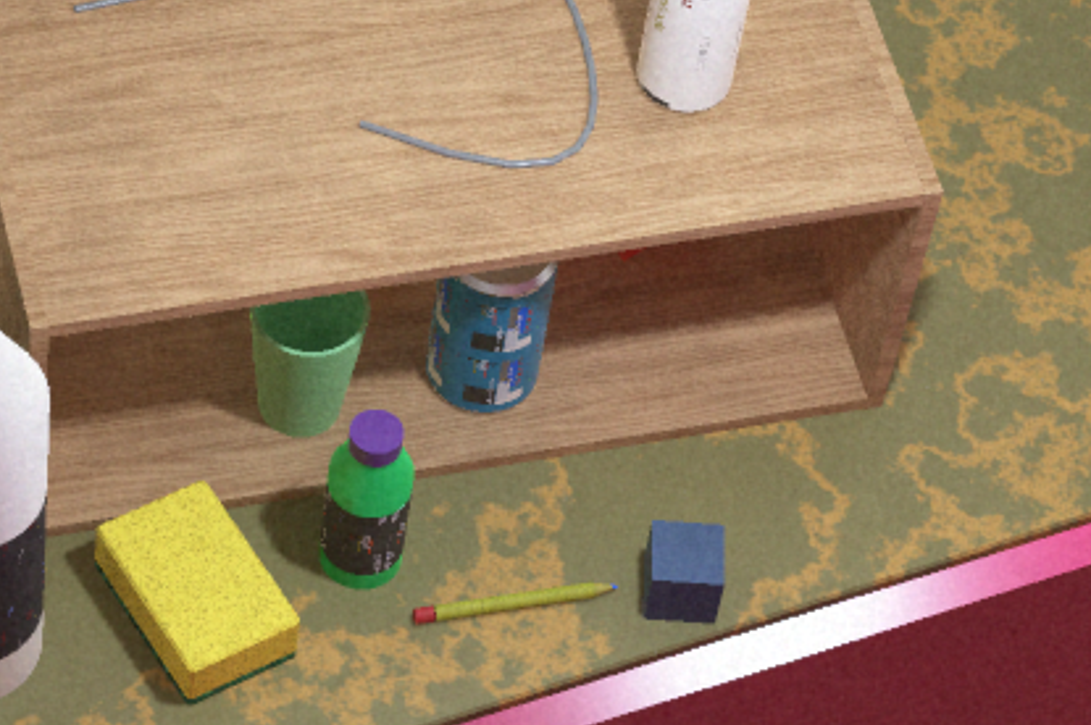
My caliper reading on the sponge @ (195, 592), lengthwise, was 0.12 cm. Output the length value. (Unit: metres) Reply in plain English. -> I think there's been a mix-up: it looks like 0.12 m, not 0.12 cm.
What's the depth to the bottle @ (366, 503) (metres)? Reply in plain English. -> It's 2.56 m away.
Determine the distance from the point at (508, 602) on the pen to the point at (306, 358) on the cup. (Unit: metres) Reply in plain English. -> Just about 0.18 m.
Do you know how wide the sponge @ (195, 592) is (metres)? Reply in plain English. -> I'd say 0.08 m.
